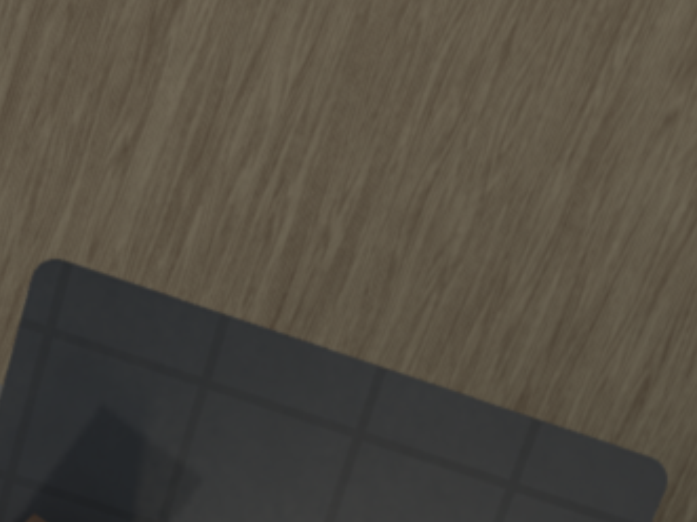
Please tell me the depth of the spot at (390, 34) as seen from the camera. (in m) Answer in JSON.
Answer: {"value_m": 1.22}
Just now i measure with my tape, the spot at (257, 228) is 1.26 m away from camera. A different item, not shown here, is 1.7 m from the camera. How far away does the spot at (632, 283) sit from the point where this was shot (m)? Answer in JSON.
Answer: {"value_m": 1.24}
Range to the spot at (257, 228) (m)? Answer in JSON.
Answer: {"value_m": 1.26}
